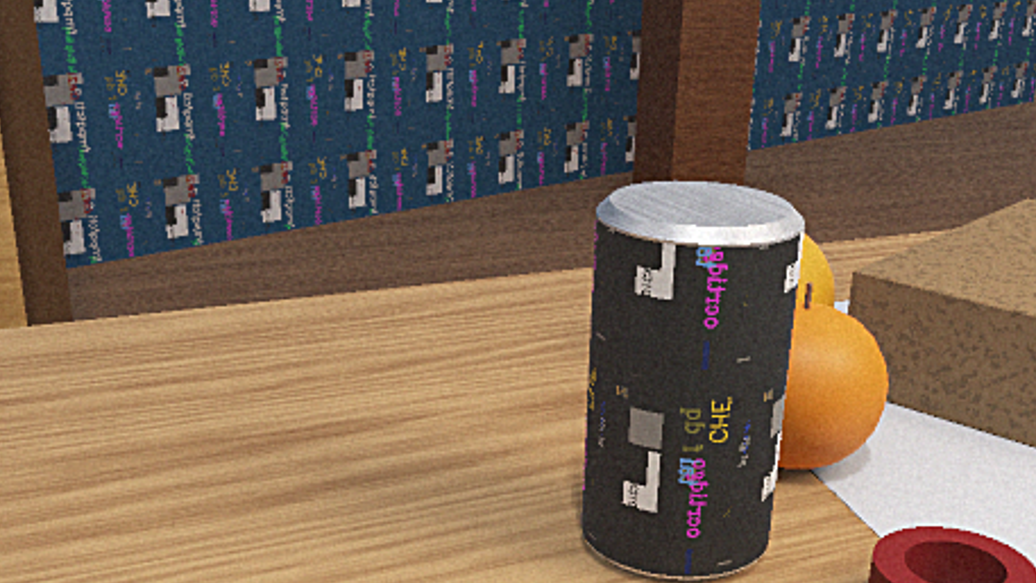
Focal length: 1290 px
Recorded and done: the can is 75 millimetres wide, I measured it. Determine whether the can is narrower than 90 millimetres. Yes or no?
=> yes
